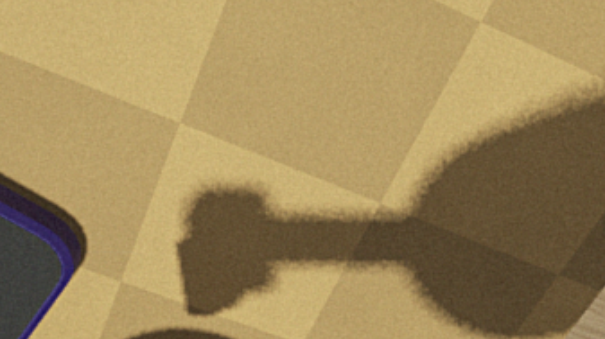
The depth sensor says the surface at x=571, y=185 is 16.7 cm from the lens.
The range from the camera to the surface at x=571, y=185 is 16.7 cm.
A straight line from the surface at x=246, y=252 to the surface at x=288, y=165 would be 2.5 cm long.
